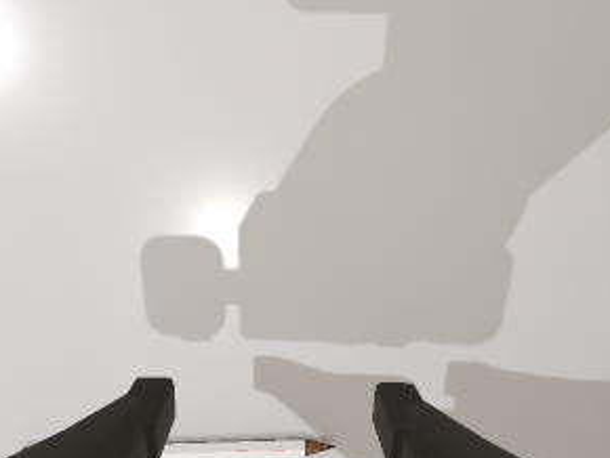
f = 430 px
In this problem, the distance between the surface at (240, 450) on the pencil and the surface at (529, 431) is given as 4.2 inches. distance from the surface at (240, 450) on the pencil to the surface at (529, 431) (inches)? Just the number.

4.2

